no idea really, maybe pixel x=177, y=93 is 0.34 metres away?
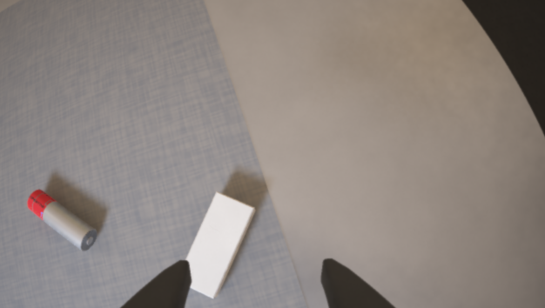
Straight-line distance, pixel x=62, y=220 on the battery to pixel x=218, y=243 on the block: 0.13 metres.
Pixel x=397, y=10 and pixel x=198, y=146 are 0.244 metres apart.
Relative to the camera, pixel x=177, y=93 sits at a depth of 0.272 metres.
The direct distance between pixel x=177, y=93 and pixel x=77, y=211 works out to 0.136 metres.
